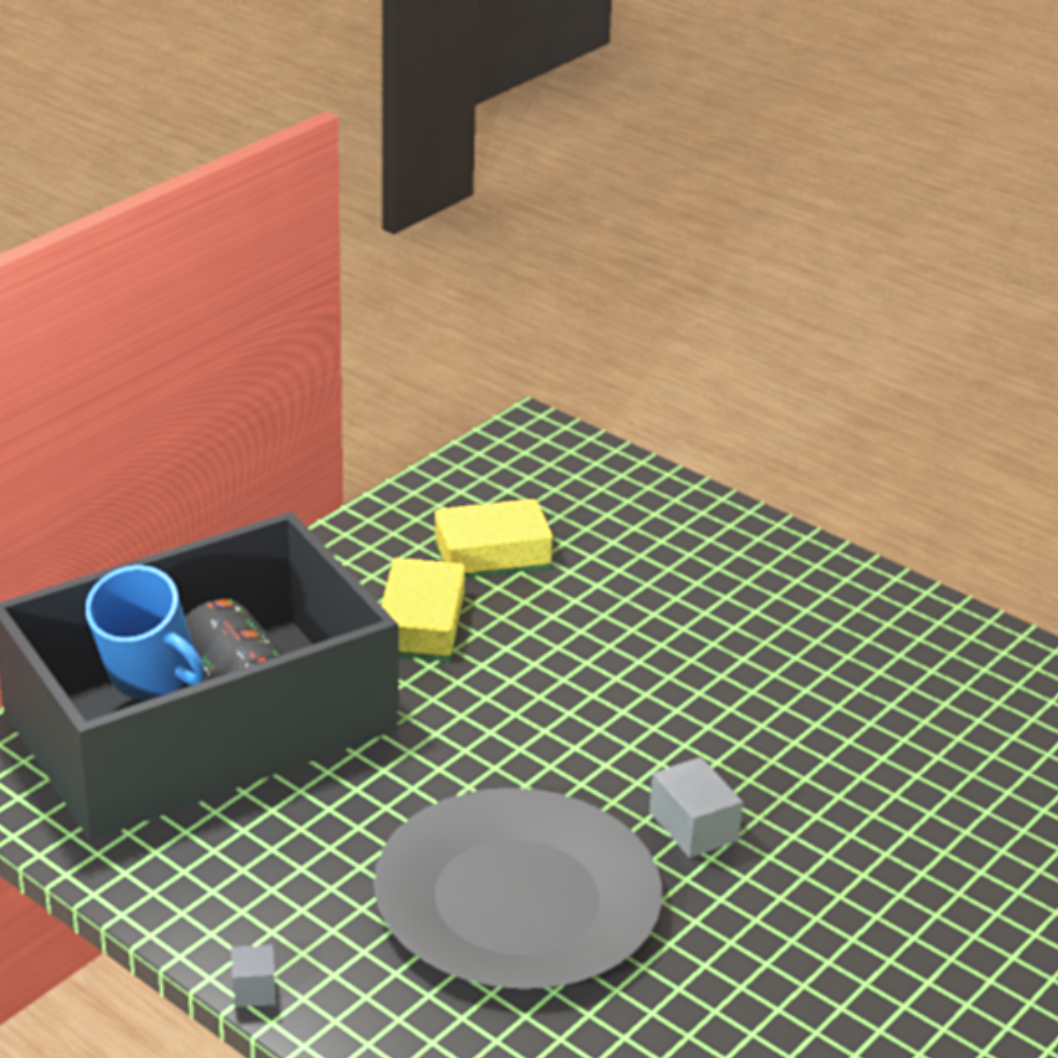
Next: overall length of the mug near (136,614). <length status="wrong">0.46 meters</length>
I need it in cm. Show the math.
Depth: about 194.9 cm
Edge pixels: (119, 571), (164, 693)
Apparent size = sqrt((164 - 119)^2 + (693 - 571)^2) = 130 px
Focal length: about 2230 px
Physical size = depth * apparent size / focal length = 194.9 * 130 / 2230 = 11.4 cm
